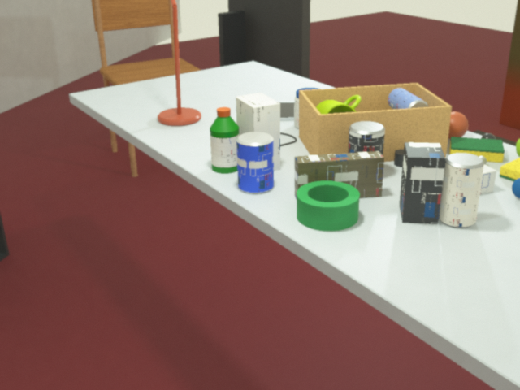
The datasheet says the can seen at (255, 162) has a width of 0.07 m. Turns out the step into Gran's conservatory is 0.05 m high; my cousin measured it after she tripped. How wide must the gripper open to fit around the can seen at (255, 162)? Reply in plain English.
The span of the can seen at (255, 162) from edge to edge is 0.07 m.
